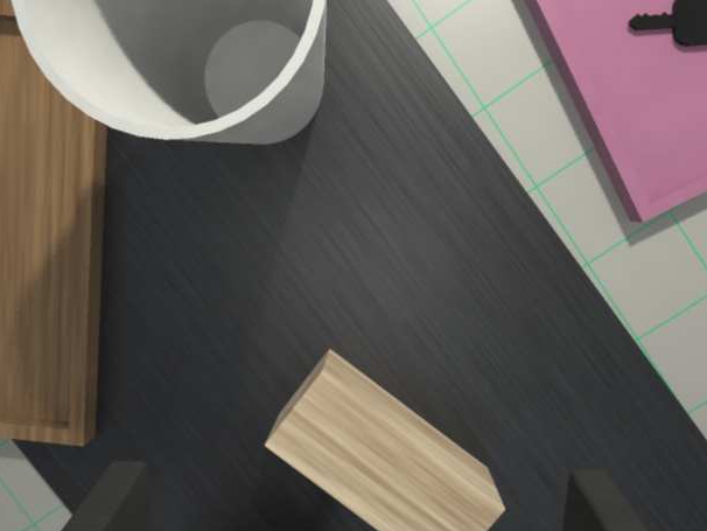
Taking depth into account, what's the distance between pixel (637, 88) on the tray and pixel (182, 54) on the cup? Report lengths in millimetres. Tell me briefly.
About 201 mm.
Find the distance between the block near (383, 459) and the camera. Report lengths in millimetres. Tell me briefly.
224 mm from the camera.
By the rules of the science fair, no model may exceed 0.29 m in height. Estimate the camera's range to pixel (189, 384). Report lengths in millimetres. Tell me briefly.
Depth: 261 mm.
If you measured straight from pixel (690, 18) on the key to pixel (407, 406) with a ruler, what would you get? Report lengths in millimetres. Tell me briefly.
Roughly 216 mm in a straight line.
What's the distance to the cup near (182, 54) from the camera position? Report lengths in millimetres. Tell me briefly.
Around 219 mm.
